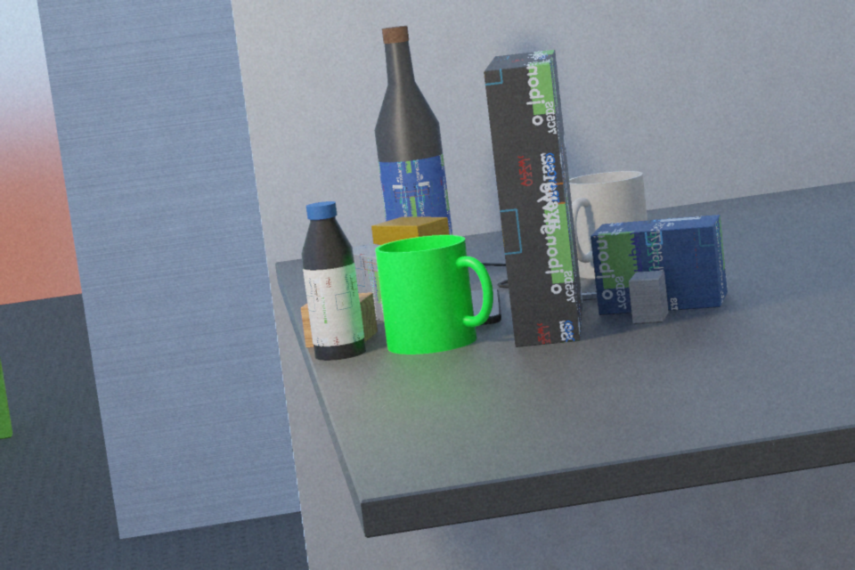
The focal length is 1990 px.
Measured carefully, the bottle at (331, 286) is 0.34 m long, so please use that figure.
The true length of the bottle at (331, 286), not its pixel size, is 0.34 m.
